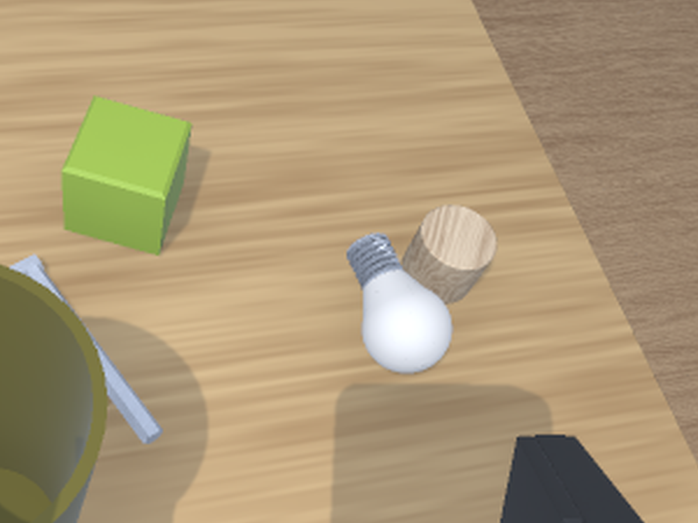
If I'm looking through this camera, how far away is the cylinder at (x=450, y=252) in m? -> 0.317 m
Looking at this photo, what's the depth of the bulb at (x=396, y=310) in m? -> 0.292 m
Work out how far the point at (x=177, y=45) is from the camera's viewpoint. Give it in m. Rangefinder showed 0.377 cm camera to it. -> That 0.377 cm doesn't fit this picture. I'd estimate 0.377 m.
